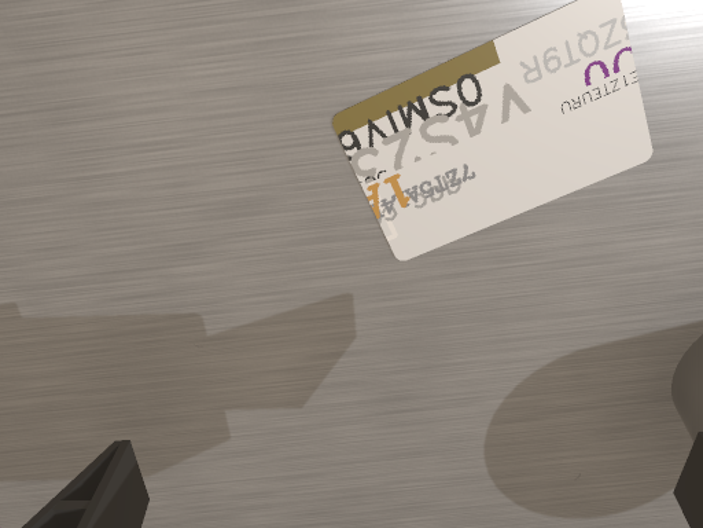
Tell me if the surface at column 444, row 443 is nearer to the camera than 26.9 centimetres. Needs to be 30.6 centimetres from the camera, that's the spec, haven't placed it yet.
Yes.
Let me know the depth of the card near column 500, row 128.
The z-distance from the camera to the card near column 500, row 128 is 17.2 centimetres.
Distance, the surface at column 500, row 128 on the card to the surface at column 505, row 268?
Straight-line distance, the surface at column 500, row 128 on the card to the surface at column 505, row 268: 4.9 centimetres.
